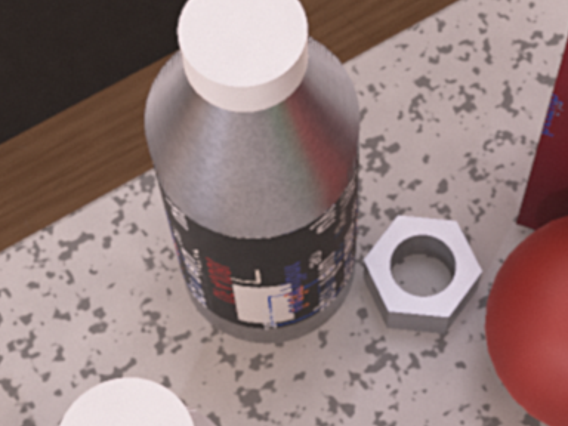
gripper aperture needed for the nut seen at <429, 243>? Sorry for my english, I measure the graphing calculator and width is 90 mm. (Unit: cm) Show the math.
Distance ≈ 48.1 cm
Endpoints: (365, 269), (478, 280)
Apparent size = √((478 − 365)² + (280 − 269)²) = 114 px
Focal length ≈ 1550 px
Real size = distance × apparent size / focal length = 48.1 × 114 / 1550 = 3.5 cm
